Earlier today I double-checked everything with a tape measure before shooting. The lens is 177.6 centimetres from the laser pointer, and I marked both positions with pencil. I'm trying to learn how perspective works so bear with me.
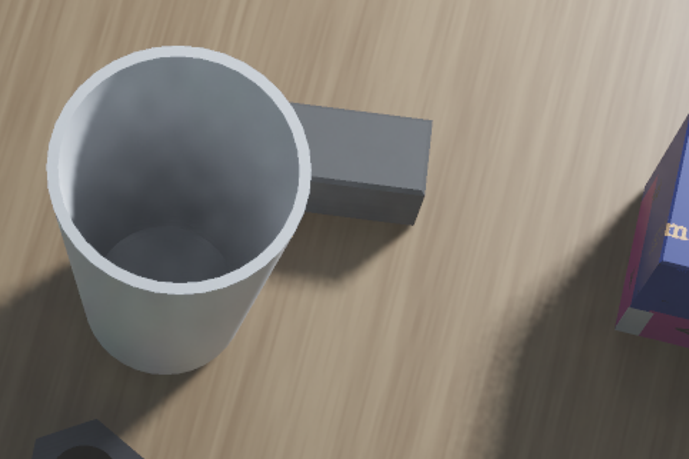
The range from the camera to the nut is 77.3 centimetres.
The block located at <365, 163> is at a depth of 78.3 centimetres.
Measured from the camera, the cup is 78.6 centimetres away.
